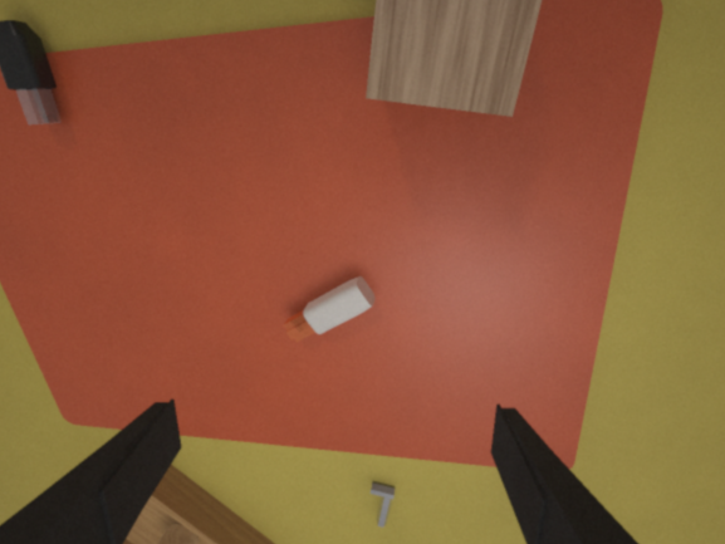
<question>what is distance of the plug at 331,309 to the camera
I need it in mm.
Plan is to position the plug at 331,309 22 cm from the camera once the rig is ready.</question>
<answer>183 mm</answer>
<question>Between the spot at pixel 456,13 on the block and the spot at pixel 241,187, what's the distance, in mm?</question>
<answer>118 mm</answer>
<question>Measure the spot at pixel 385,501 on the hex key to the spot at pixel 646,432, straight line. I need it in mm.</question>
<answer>154 mm</answer>
